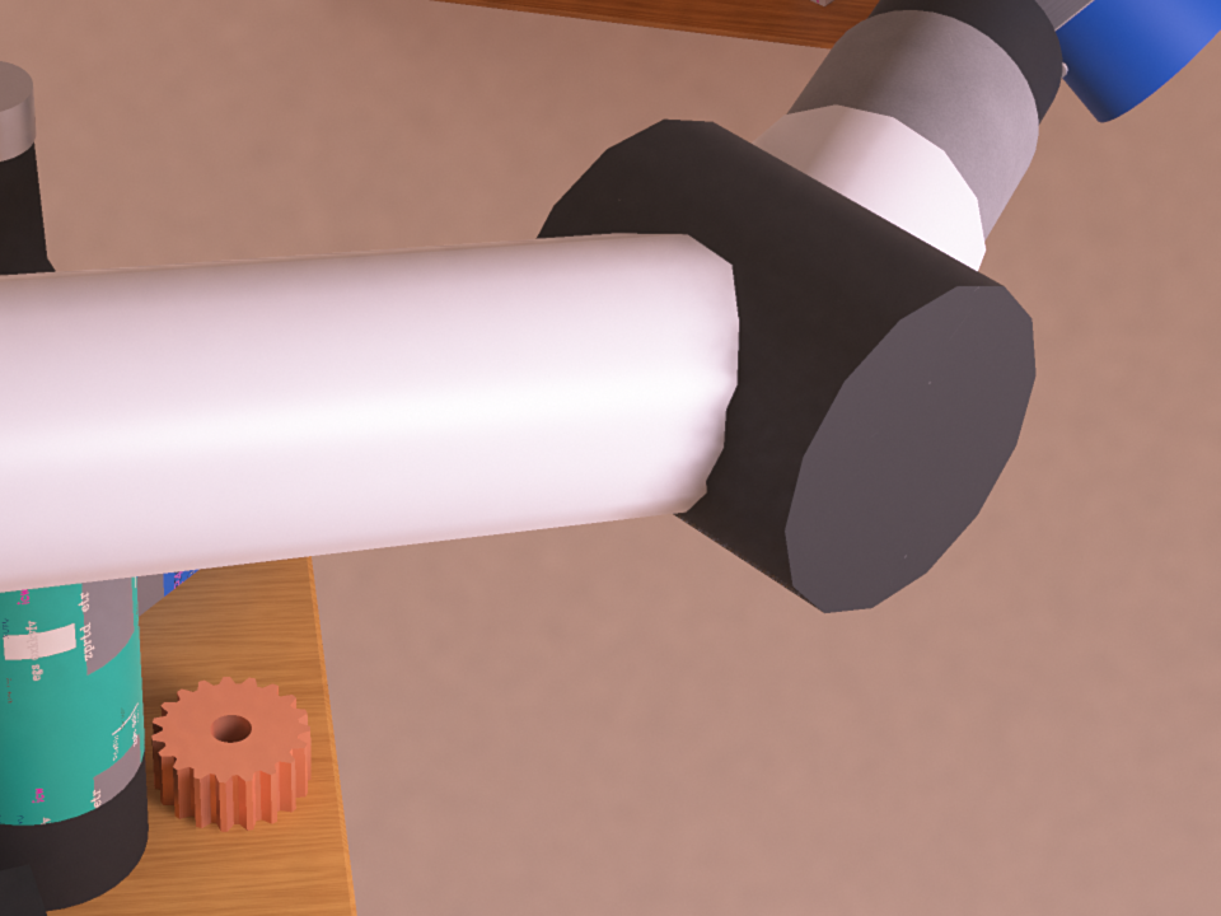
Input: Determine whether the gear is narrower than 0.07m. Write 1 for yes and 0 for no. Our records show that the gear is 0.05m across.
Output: 1
